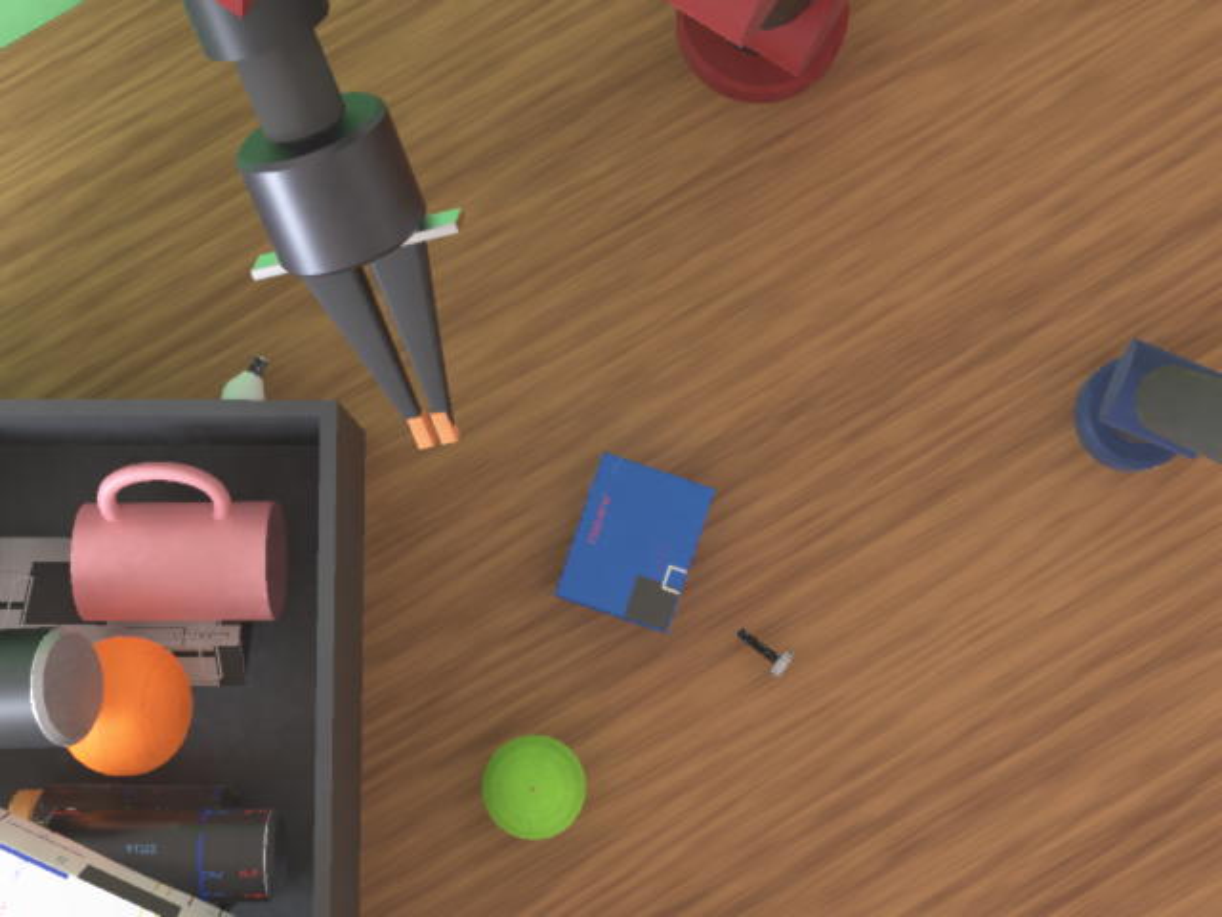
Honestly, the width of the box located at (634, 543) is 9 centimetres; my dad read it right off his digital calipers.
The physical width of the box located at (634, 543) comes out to 9 centimetres.
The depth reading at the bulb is 192 centimetres.
